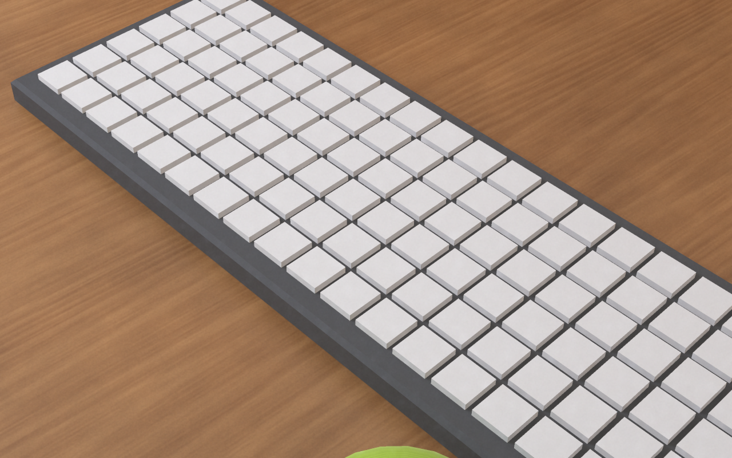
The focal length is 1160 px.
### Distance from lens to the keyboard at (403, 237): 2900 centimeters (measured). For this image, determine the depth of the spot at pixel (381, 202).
47.4 centimeters.

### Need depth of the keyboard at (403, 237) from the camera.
It looks closer to 45.5 centimeters, so I'd double-check that 2900 centimeters.

